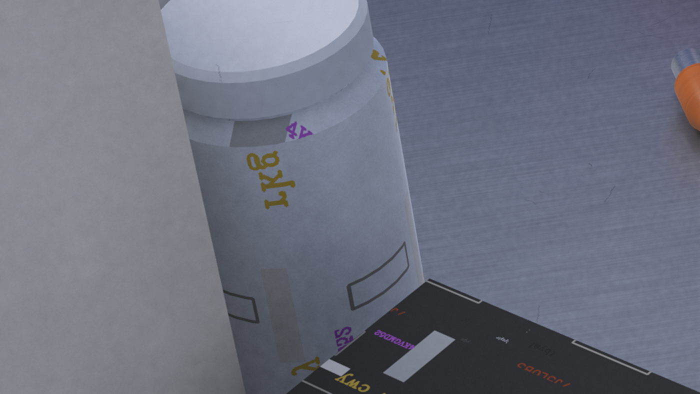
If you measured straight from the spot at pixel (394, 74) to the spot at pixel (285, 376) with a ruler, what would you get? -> 193 mm
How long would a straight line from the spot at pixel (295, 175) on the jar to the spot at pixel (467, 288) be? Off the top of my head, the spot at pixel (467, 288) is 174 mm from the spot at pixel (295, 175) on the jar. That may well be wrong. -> 121 mm
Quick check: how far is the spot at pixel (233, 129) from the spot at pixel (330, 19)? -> 38 mm
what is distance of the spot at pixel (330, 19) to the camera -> 735 mm
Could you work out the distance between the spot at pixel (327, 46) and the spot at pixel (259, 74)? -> 19 mm
